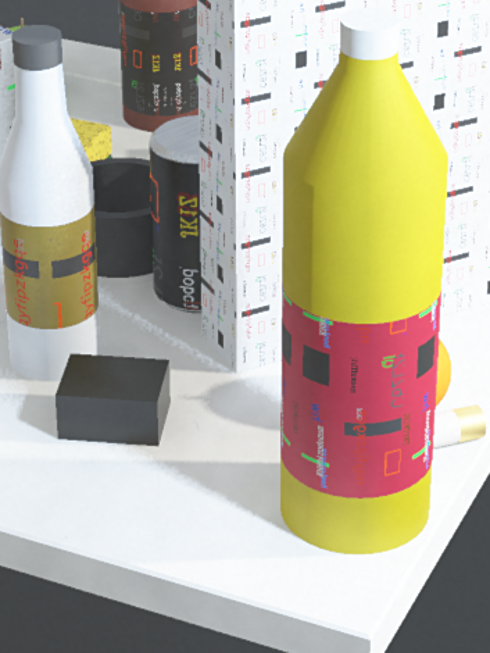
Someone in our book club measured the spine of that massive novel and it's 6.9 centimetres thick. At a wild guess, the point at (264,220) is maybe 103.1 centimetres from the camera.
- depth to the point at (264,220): 126 centimetres
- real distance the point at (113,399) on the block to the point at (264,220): 14.8 centimetres
